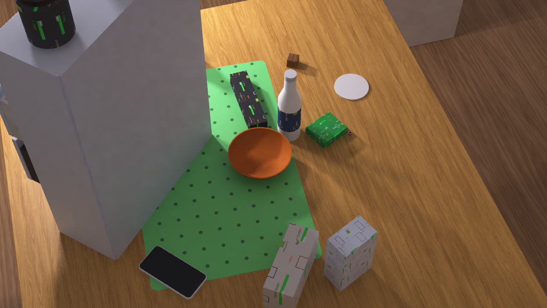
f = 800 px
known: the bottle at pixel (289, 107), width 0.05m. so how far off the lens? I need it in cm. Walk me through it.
True size = 5.0 cm (from the question)
Edges: (277, 105), (301, 105)
Size in pixels = 301 - 277 = 24 px
Distance = focal length * true size / size in pixels = 800 * 5.0 / 24 = 166.7 cm
